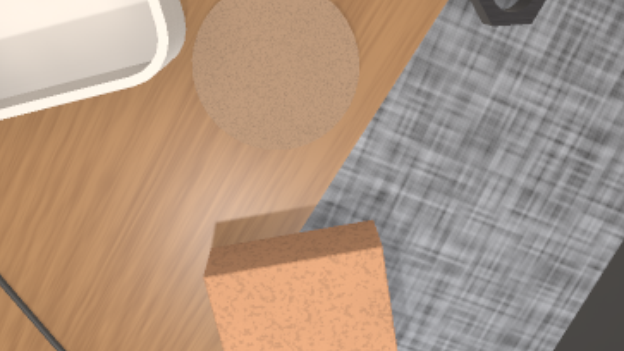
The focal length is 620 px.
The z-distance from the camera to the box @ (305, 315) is 385 mm.
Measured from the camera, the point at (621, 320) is 1151 mm away.
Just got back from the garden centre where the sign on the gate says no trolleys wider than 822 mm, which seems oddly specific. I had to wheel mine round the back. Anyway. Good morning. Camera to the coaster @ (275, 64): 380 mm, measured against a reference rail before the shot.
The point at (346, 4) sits 375 mm from the camera.
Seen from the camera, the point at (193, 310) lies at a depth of 436 mm.
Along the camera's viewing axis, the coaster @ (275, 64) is 380 mm out.
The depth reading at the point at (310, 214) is 416 mm.
